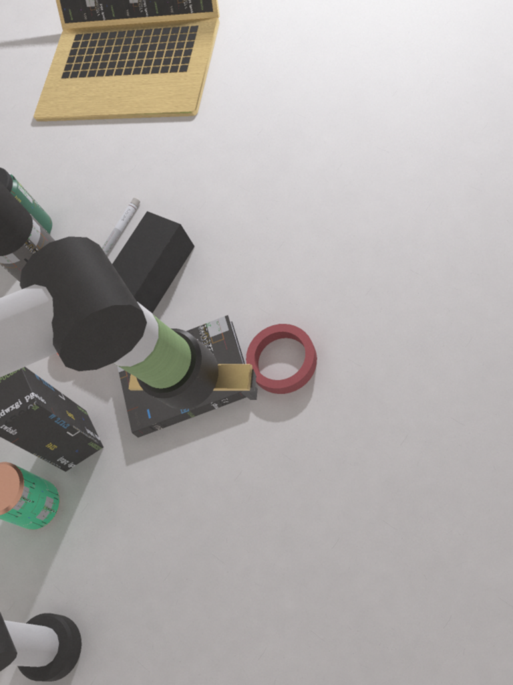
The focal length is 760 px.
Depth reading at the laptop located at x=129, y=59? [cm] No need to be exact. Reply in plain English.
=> About 145 centimetres.
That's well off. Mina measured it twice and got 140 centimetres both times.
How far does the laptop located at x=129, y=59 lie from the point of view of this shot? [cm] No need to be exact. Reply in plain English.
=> Using the given value, 140 centimetres.
